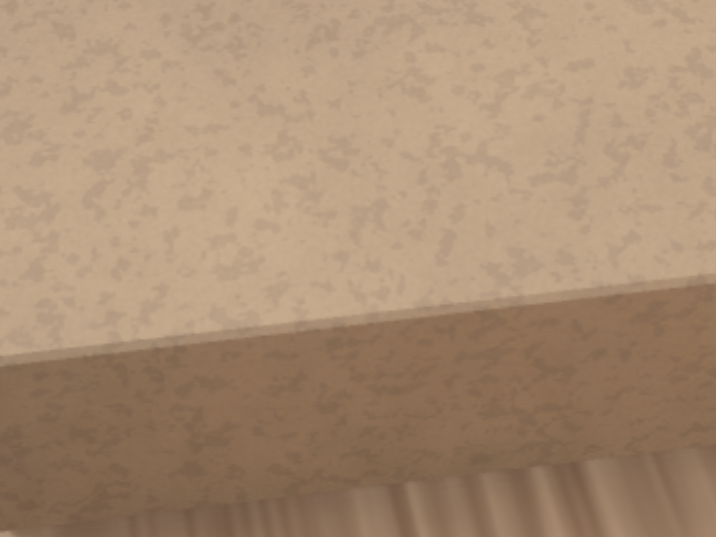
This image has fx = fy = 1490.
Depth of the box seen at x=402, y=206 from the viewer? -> It's roughly 17.6 cm from the lens.
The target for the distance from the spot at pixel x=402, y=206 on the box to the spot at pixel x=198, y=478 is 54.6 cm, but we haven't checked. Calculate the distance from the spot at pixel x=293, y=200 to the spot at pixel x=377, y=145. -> ~1.3 cm
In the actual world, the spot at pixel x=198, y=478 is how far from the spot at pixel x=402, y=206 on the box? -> It's about 4.4 cm.
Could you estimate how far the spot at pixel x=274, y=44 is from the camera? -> Looks like 19.4 cm.
